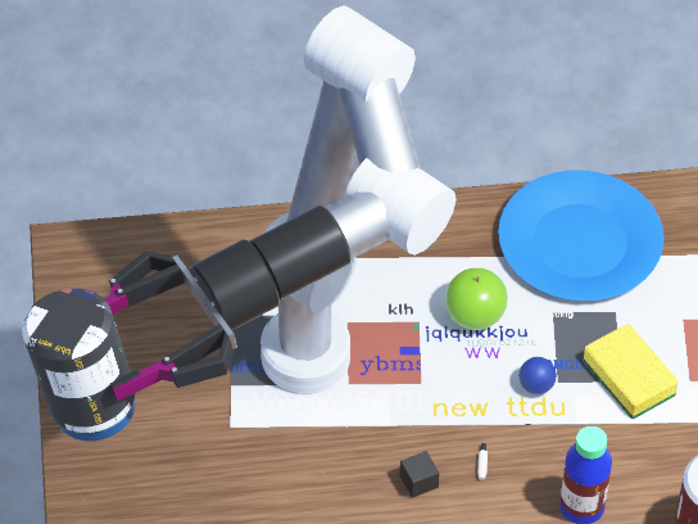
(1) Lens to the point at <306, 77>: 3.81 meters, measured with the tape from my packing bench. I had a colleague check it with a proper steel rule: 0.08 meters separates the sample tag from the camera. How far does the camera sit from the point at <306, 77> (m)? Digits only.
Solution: 3.81
